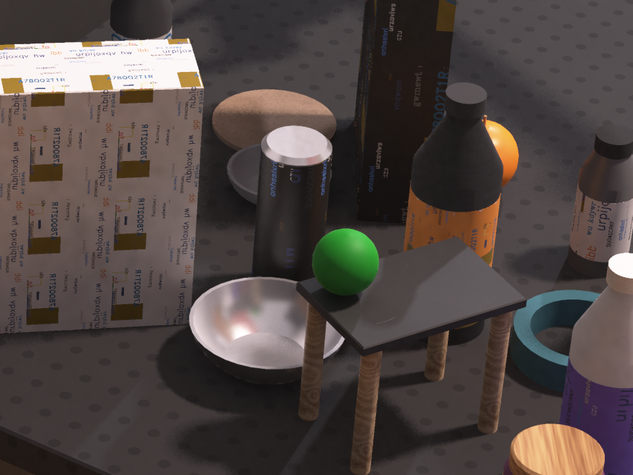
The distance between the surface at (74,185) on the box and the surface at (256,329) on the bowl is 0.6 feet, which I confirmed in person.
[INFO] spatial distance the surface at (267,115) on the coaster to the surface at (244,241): 0.6 feet
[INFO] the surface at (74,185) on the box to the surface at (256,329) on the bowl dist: 0.6 feet
